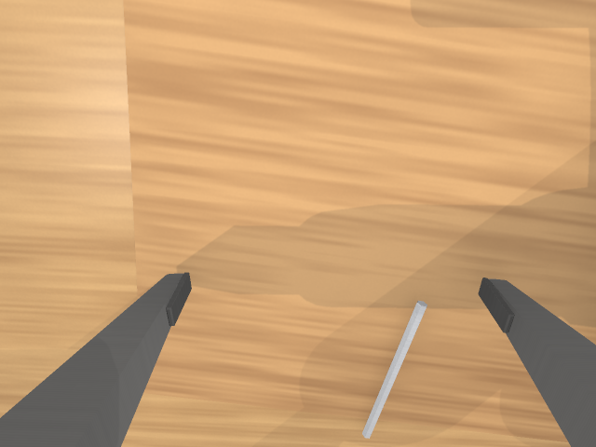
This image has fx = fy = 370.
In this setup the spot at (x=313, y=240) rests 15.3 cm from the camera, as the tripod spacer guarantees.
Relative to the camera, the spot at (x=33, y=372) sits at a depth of 18.8 cm.
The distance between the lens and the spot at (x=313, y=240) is 15.3 cm.
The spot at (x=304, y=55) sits 12.4 cm from the camera.
